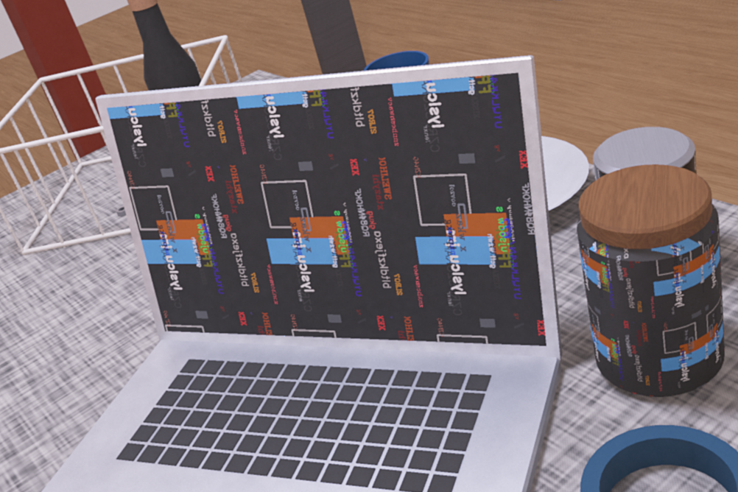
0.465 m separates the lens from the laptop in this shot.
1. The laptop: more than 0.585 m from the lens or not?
No.
